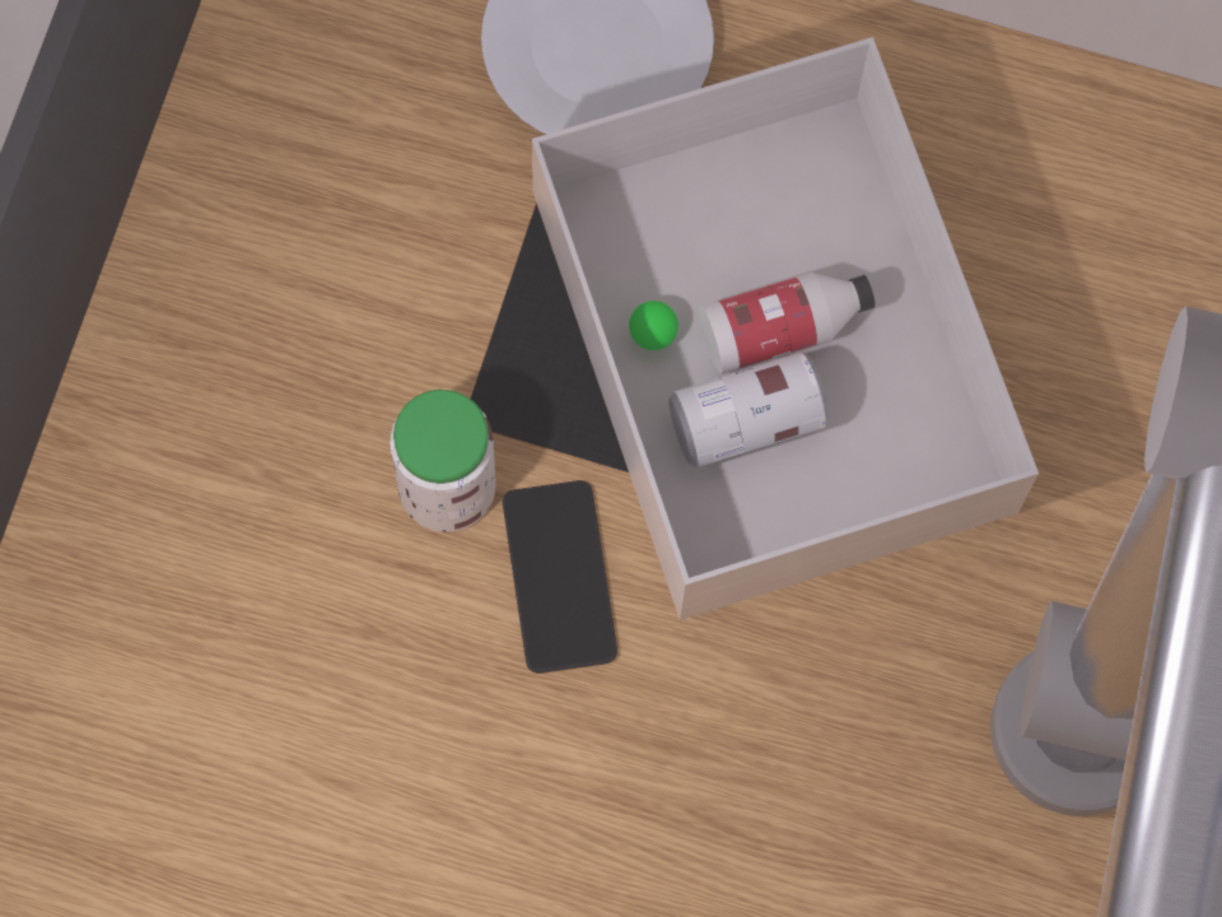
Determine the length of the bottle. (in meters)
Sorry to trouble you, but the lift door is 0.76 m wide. Estimated 0.15 m.
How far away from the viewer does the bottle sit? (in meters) 2.66 m or so.
